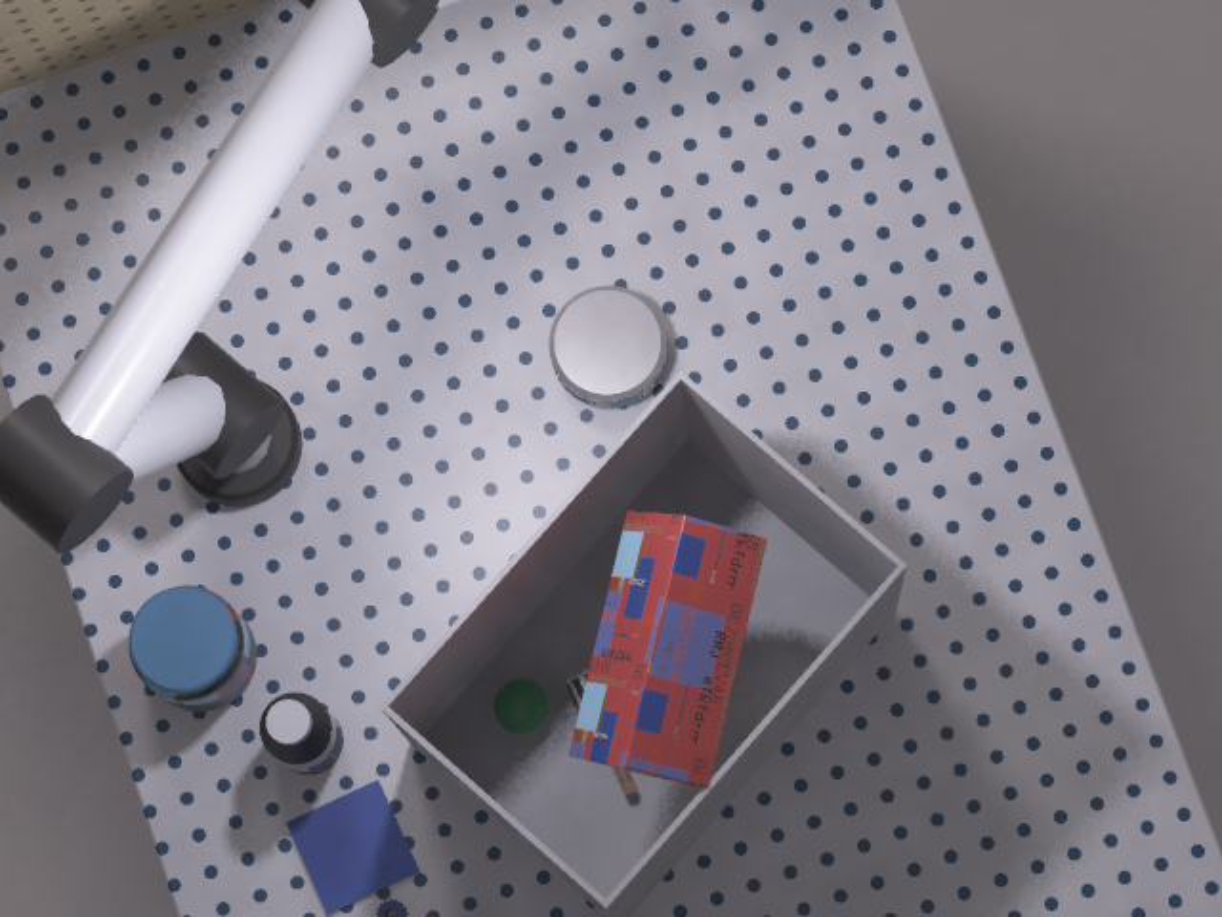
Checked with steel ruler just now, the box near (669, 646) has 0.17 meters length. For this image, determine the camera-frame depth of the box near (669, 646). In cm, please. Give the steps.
Actual size ≈ 17.0 cm (your figure)
Edges: (638, 773), (698, 520)
Size in pixels = √((698 − 638)² + (773 − 520)²) = 260 px
Focal length ≈ 3770 px
Distance = focal length × actual size / size in pixels = 3770 × 17.0 / 260 = 246.5 cm
